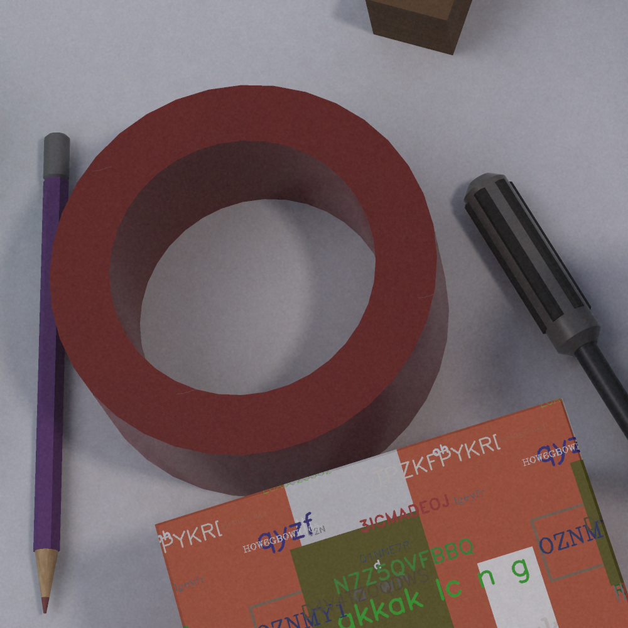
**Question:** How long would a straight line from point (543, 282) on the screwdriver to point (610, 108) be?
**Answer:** 6.5 cm

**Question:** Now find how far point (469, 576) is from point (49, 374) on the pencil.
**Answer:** 16.5 cm

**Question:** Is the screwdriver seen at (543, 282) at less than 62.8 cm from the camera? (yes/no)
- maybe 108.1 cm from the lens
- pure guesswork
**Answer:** no

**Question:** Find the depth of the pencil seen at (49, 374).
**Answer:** 77.6 cm

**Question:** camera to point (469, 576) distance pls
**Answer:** 67.3 cm

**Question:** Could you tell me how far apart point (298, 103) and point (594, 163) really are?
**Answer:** 9.7 cm

